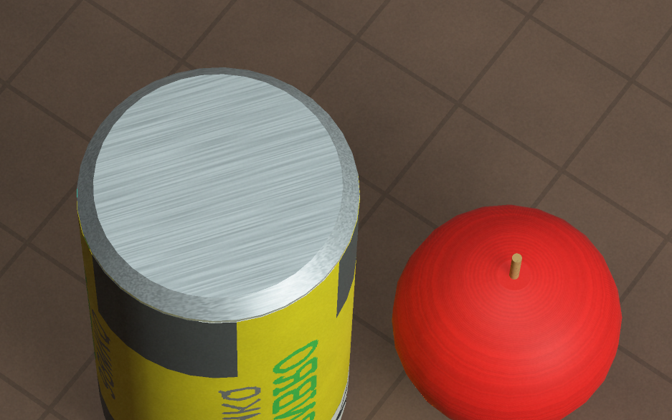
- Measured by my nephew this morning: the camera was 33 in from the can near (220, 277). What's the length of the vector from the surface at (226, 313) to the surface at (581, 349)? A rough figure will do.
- 5 in.
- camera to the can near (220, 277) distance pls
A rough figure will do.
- 33 in.
